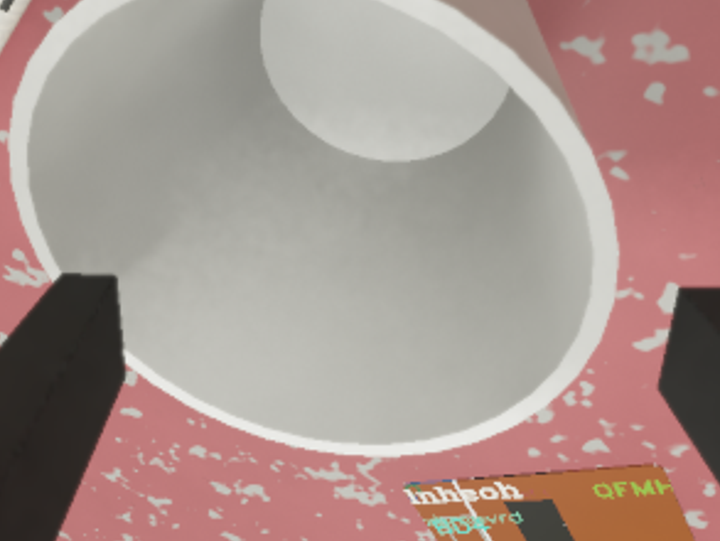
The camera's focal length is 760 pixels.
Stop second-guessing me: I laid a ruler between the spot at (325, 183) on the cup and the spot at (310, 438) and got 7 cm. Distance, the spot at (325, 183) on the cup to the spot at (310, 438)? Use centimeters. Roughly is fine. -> 7 cm
